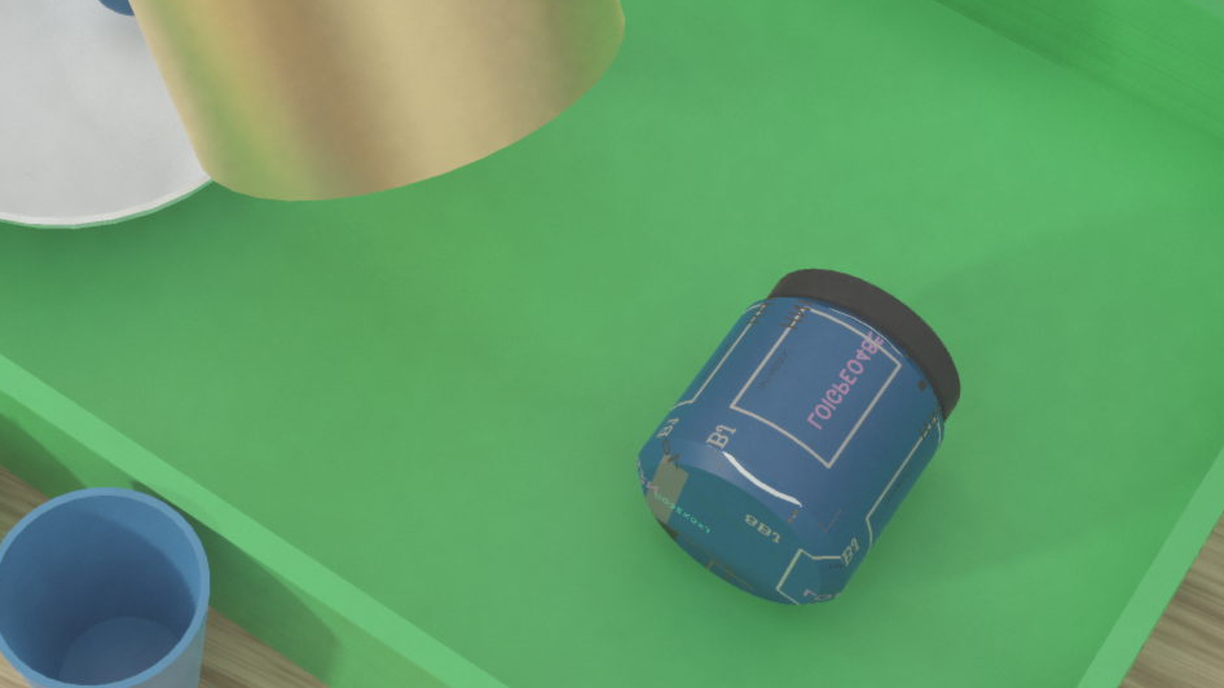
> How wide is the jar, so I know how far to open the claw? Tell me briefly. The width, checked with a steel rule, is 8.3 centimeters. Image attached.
8.3 centimeters
